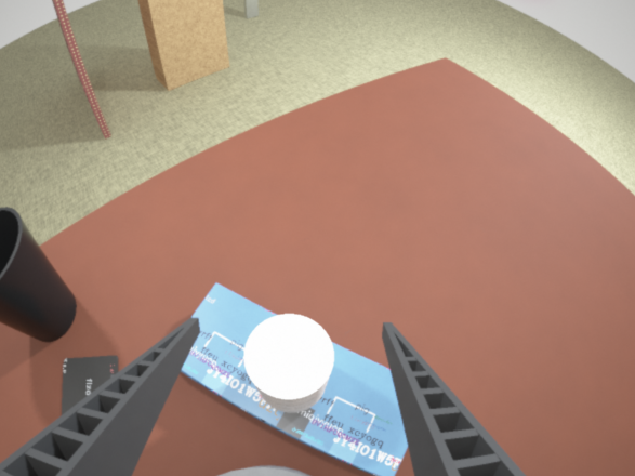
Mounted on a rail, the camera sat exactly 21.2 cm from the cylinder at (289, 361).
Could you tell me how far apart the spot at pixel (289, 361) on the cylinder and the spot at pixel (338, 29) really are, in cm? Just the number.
298.4

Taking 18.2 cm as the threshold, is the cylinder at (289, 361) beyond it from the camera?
Yes

